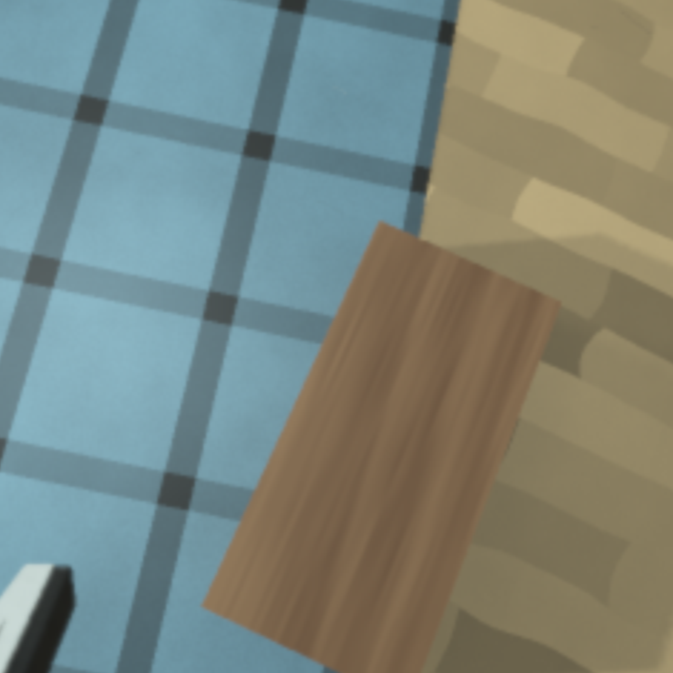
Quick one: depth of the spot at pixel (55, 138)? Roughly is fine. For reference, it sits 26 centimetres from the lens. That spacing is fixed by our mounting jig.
26 centimetres
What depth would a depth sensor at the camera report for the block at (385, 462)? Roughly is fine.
22 centimetres
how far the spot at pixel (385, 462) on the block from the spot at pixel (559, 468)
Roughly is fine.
6 centimetres
